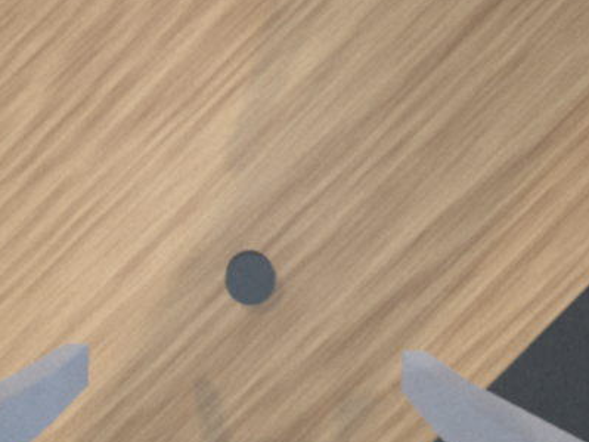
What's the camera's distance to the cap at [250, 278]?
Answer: about 264 mm
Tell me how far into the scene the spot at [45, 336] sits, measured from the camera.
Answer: about 278 mm
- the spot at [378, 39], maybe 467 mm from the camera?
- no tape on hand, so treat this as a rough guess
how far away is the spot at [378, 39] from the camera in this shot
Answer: about 292 mm
